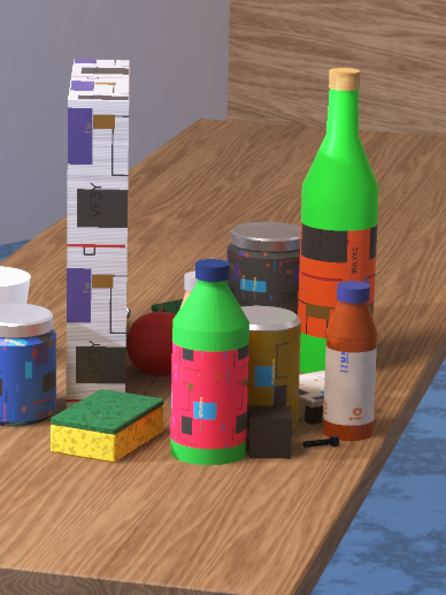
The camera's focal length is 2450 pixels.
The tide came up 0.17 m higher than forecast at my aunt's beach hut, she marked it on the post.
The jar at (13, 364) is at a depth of 2.24 m.
